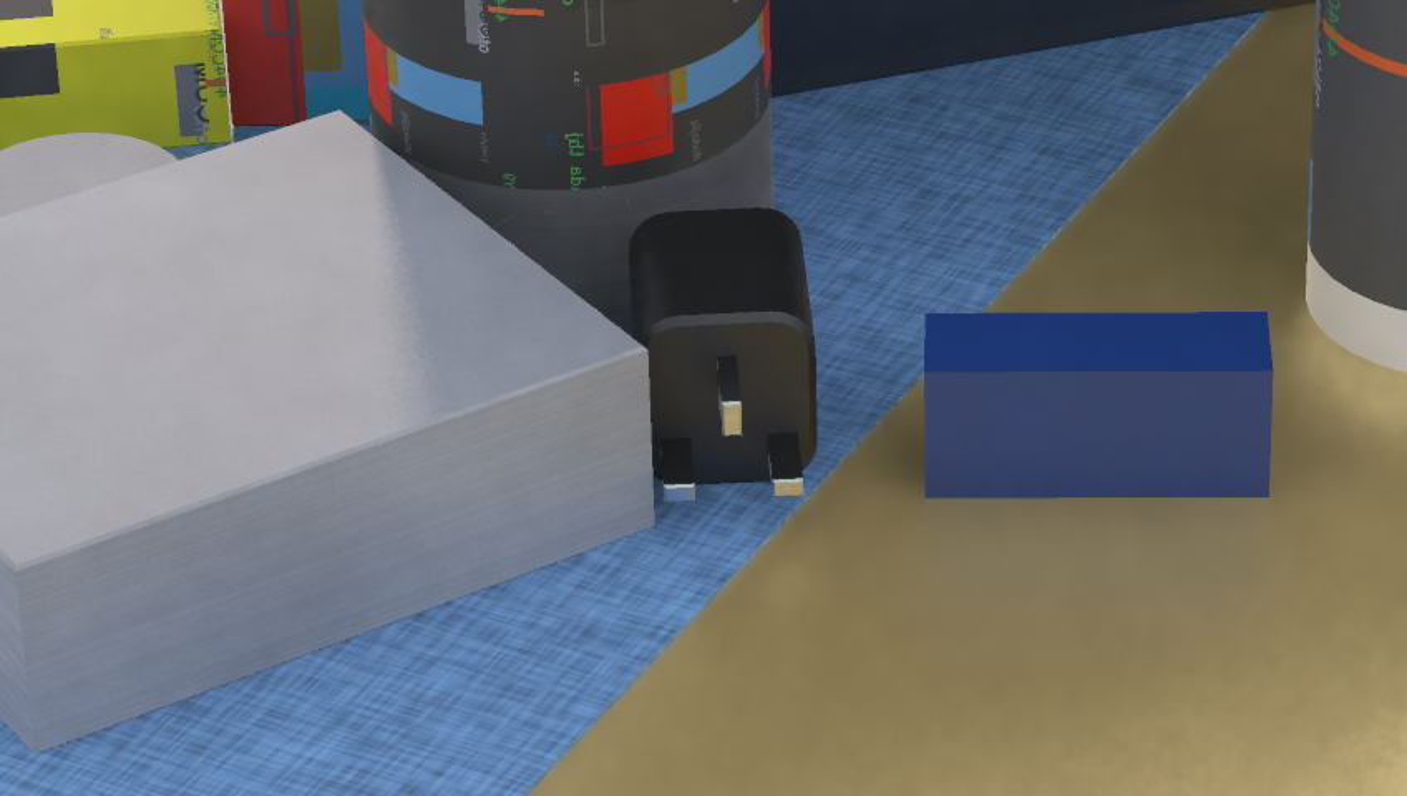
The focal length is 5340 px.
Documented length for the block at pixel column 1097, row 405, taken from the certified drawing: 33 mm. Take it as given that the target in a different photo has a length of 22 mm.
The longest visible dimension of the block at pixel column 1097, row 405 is 33 mm.
